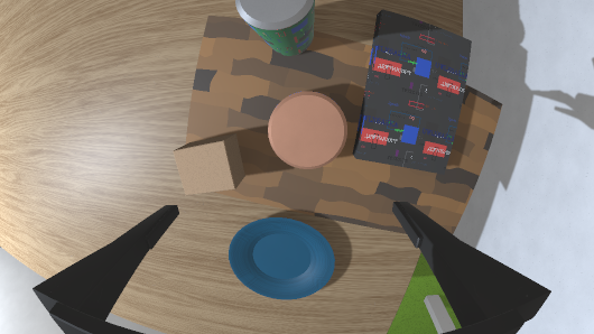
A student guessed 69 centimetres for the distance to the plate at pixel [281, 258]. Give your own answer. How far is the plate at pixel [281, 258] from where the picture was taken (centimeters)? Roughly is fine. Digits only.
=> 35
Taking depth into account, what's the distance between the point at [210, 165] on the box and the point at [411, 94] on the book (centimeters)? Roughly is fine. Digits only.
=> 24
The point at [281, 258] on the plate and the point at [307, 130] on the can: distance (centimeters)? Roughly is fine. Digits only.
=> 20
